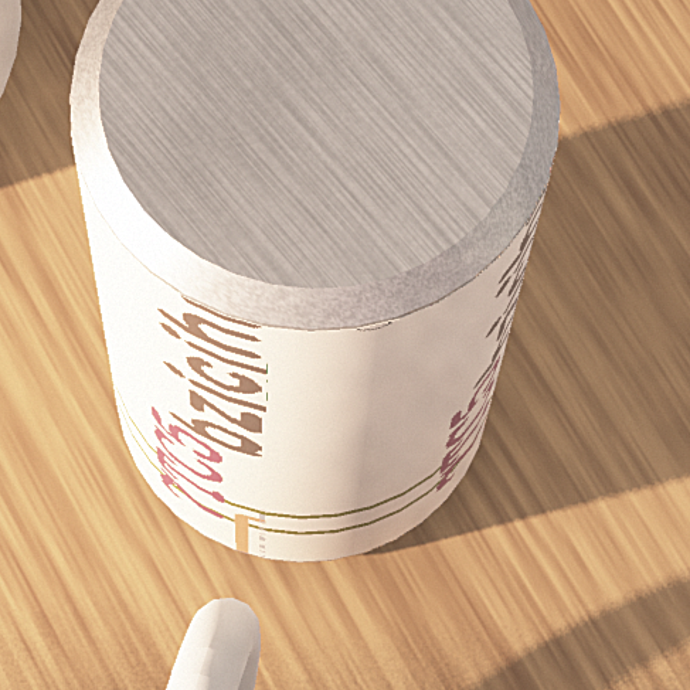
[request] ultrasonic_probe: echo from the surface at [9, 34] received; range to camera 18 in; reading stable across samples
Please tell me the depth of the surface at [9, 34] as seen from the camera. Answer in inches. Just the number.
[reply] 18
